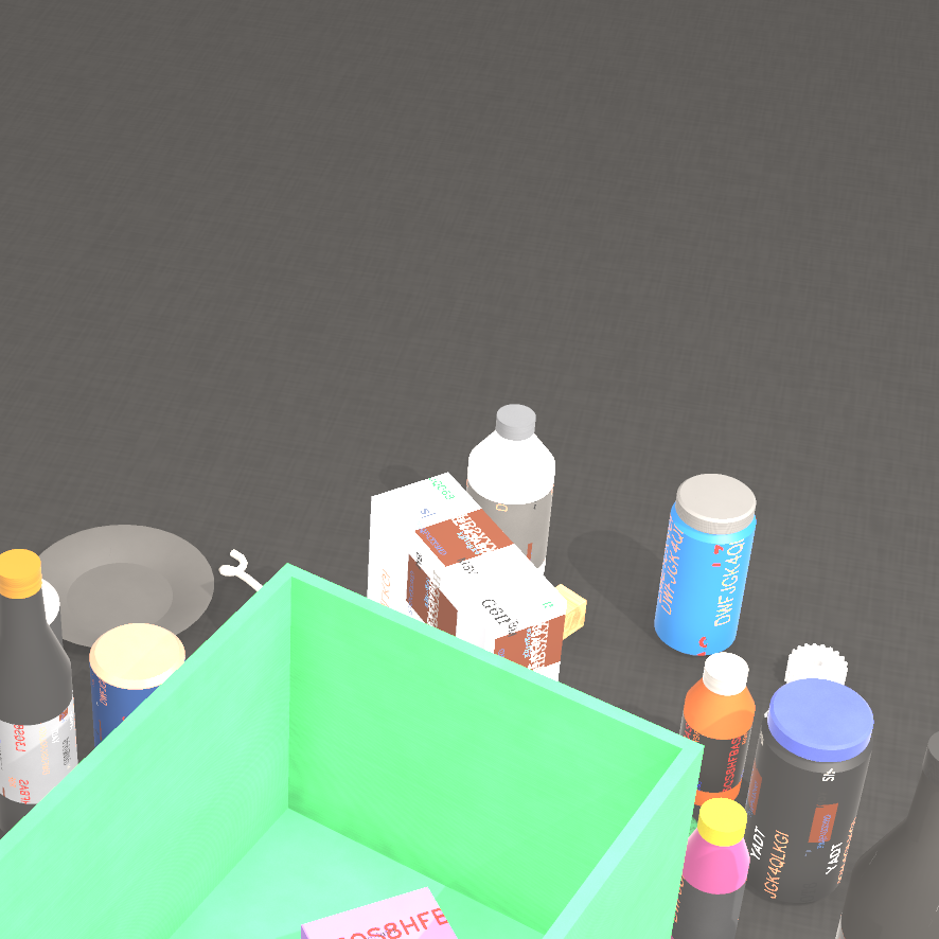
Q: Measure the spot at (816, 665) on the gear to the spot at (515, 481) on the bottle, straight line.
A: 27 centimeters
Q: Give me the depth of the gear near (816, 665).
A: 169 centimeters
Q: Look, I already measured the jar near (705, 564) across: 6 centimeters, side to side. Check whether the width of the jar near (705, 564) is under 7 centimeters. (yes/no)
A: Yes
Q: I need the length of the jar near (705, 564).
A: 14 centimeters
